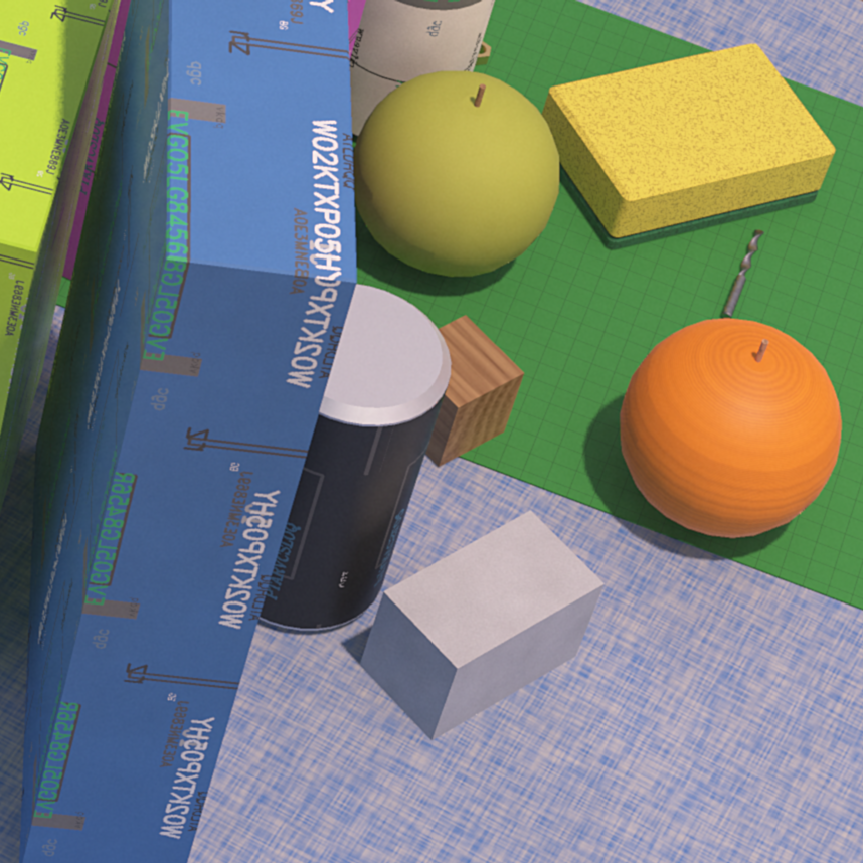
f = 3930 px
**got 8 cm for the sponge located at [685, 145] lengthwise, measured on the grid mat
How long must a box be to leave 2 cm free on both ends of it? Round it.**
That comes to 12 cm.

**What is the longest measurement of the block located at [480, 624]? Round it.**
The true length of the block located at [480, 624], not its pixel size, is 6 cm.

